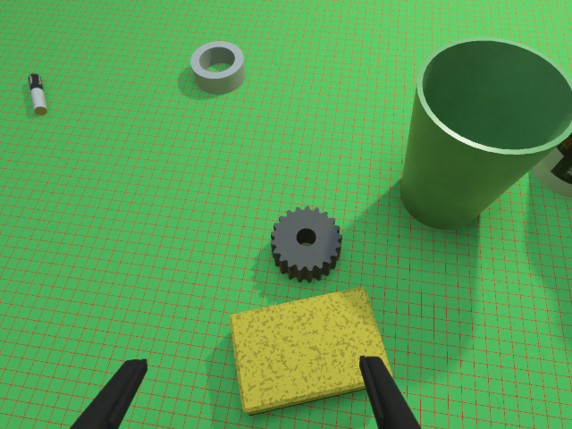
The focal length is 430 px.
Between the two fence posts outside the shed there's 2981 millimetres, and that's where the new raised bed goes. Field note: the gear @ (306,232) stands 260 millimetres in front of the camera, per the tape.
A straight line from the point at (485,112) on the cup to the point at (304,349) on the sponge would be 170 millimetres long.
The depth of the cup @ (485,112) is 253 millimetres.
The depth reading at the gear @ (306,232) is 260 millimetres.
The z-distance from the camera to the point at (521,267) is 261 millimetres.
